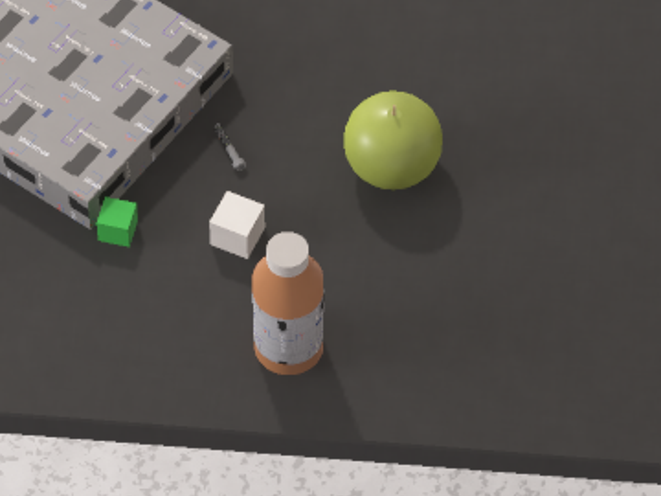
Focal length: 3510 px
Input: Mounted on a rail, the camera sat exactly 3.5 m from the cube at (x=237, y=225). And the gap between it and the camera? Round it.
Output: 3.5 m
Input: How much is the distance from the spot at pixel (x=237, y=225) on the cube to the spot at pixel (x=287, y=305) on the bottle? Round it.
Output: approximately 0.2 m
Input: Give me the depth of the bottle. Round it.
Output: approximately 3.4 m
